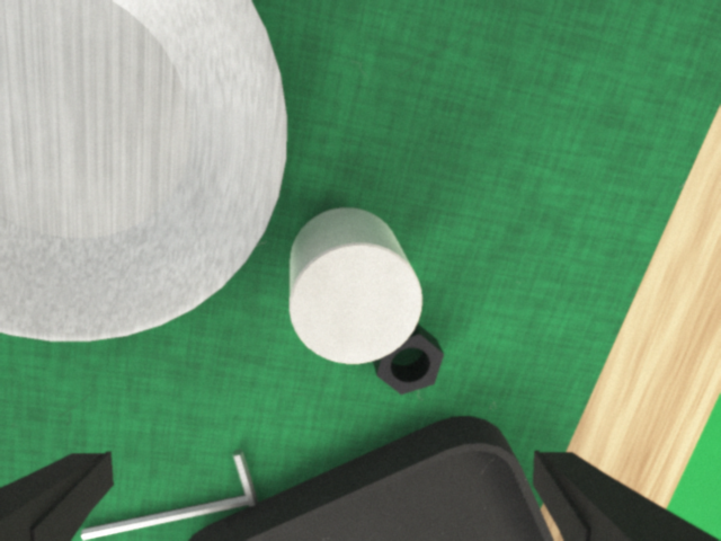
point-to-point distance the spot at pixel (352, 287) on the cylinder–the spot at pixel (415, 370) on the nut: 7.5 centimeters
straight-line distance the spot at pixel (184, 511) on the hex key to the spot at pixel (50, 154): 16.8 centimeters
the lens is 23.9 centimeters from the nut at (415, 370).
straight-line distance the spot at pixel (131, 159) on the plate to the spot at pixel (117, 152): 0.5 centimeters
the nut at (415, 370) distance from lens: 23.9 centimeters
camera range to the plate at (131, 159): 19.5 centimeters
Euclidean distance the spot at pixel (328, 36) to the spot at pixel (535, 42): 7.5 centimeters
